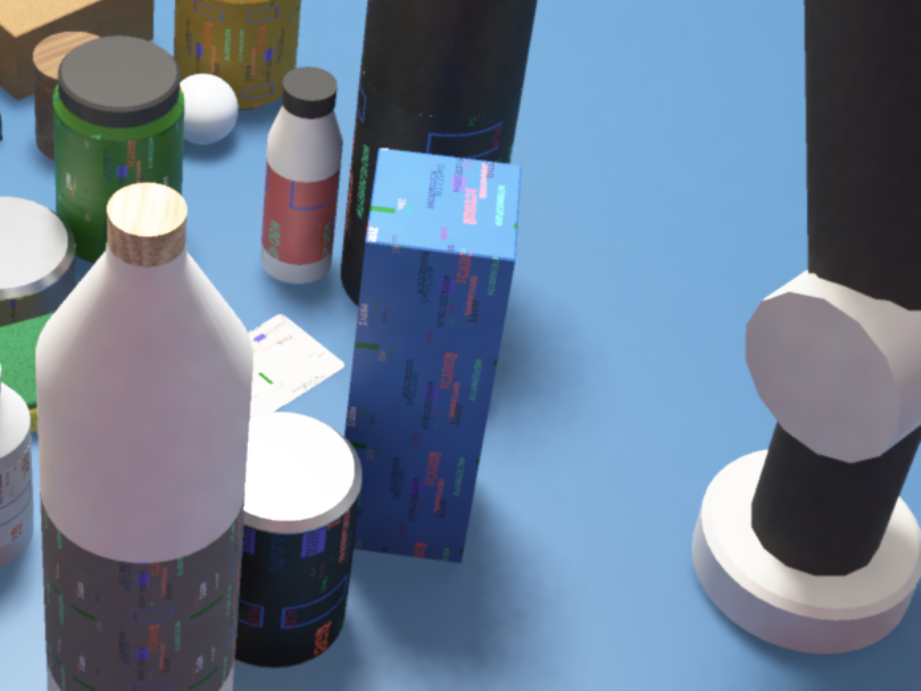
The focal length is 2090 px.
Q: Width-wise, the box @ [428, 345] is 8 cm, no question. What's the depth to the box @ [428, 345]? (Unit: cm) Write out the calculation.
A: Physical size ≈ 8.0 cm (your figure)
Edges: (354, 347), (496, 365)
Size in the image = √((496 - 354)² + (365 - 347)²) = 143 px
Depth = focal length × physical size / size in the image = 2090 × 8.0 / 143 = 116.9 cm
